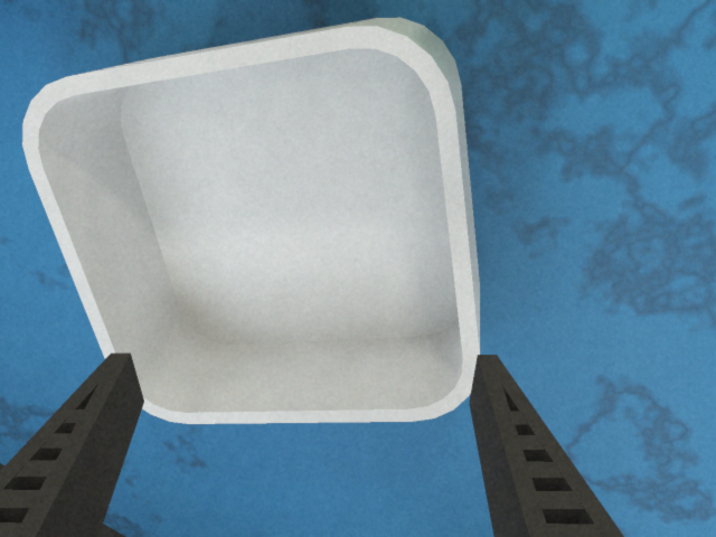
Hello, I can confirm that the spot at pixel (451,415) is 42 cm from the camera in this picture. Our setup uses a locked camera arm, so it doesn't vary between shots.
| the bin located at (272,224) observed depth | 37.8 cm |
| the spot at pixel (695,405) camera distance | 38 cm |
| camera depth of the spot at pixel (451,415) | 42 cm |
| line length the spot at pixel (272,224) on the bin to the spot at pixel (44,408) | 28.3 cm |
